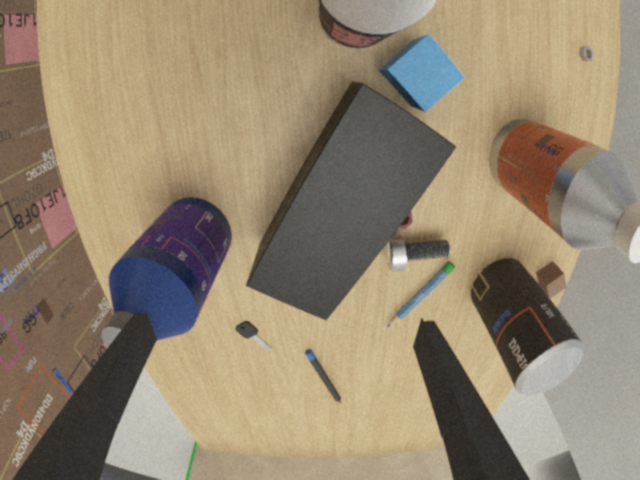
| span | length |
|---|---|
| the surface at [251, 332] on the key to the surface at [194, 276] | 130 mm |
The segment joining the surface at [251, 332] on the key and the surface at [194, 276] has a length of 130 mm.
